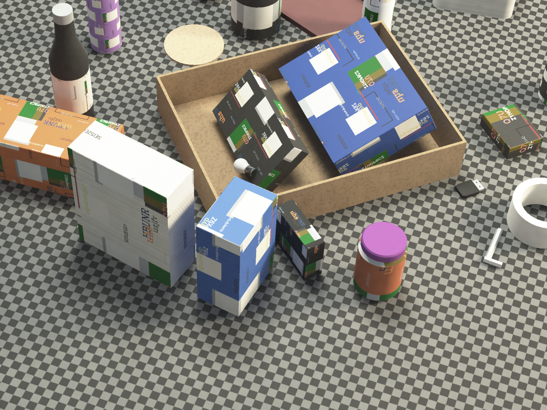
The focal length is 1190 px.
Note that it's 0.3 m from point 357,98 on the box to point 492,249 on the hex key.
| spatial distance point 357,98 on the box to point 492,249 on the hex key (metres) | 0.3 |
